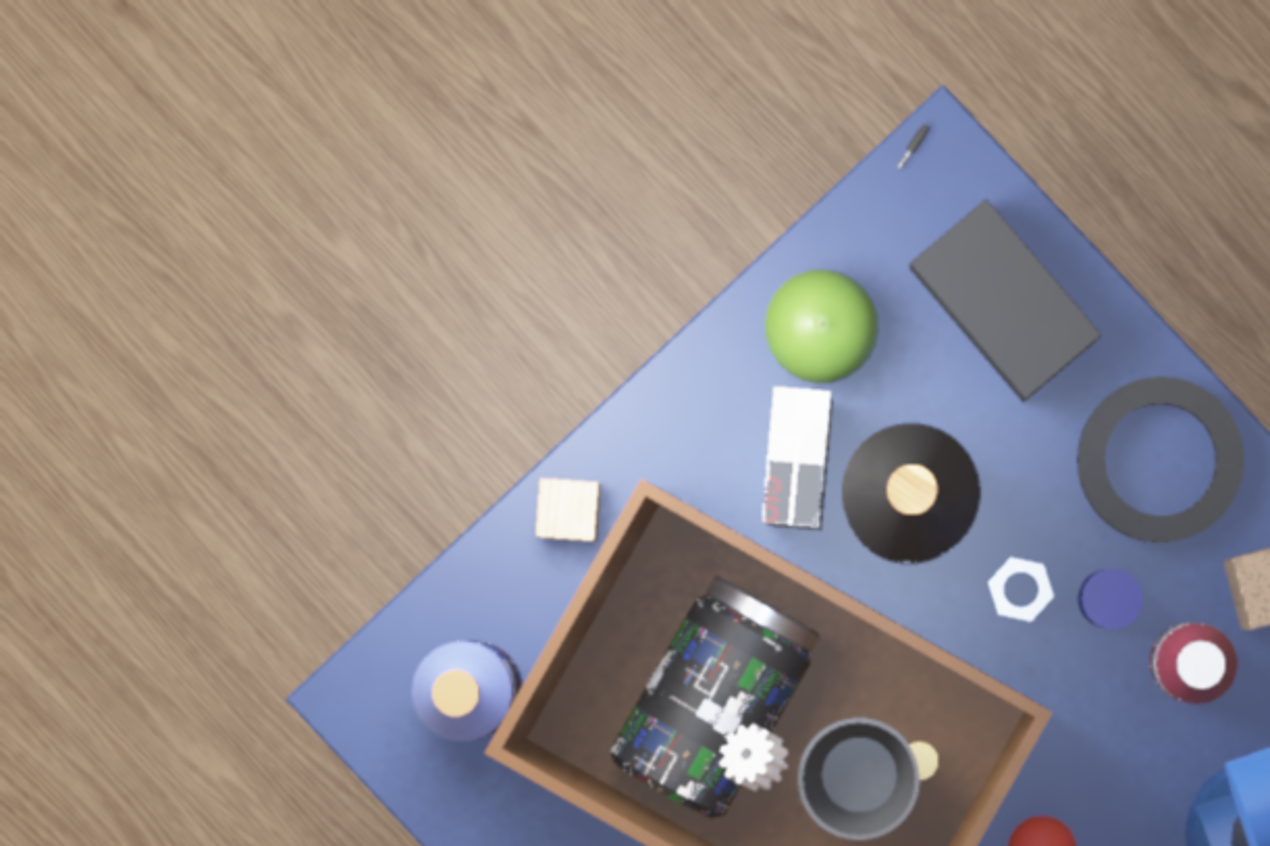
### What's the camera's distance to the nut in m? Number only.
3.26

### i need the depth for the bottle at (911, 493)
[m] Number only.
2.97

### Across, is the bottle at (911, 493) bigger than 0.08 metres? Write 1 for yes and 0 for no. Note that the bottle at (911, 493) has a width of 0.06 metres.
0

